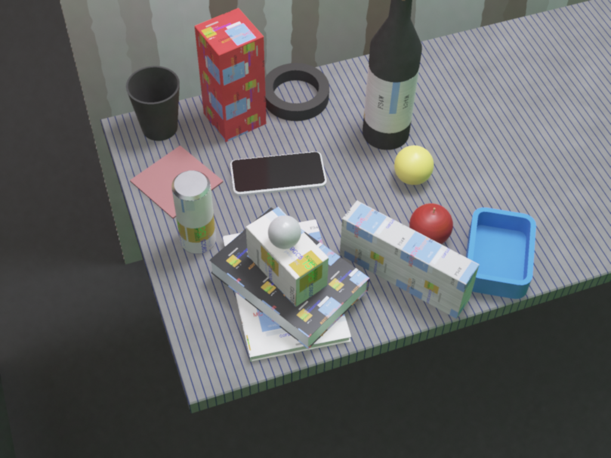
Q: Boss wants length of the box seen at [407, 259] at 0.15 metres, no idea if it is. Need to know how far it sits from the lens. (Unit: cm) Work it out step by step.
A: True size ≈ 20.0 cm
Edges: (342, 225), (471, 293)
Size in pixels = √((471 − 342)² + (293 − 225)²) = 146 px
Focal length ≈ 950 px
Depth = focal length × true size / size in pixels = 950 × 20.0 / 146 = 130.1 cm
